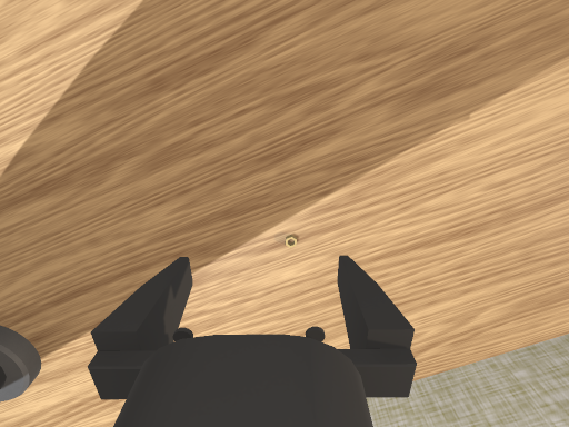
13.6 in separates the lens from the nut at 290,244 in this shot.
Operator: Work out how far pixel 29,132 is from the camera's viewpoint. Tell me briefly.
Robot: 11.5 in.
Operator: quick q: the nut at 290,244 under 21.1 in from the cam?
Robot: yep
